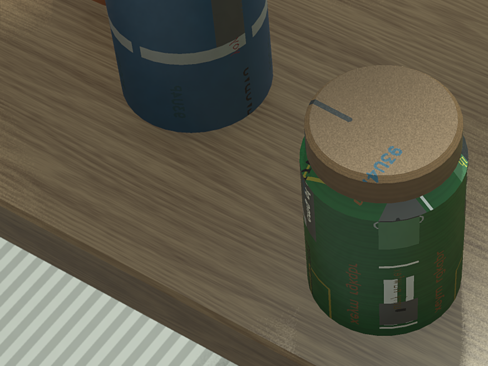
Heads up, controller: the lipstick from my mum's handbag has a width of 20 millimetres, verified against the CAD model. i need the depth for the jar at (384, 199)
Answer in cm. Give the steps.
Real size ≈ 6.0 cm
Edges: (302, 200), (466, 200)
Size in pixels = 466 − 302 = 164 px
Focal length ≈ 1570 px
Depth = focal length × real size ÷ size in pixels = 1570 × 6.0 ÷ 164 = 57.4 cm
